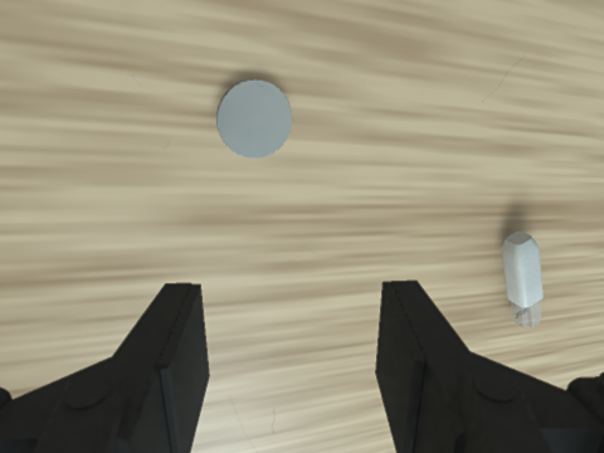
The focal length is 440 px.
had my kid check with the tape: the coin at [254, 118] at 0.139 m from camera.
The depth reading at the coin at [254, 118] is 0.139 m.
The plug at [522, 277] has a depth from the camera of 0.199 m.
